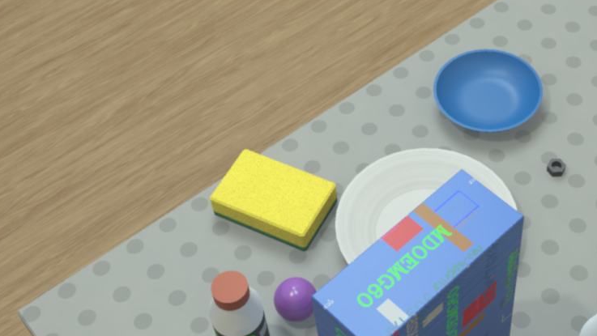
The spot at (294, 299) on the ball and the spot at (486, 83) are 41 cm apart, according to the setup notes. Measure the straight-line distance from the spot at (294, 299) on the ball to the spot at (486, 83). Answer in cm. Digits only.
41
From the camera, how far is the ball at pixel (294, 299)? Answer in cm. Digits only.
117.1
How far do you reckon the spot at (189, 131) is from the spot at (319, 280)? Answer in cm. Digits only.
134.4
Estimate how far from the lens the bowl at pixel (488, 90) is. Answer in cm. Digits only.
137.4
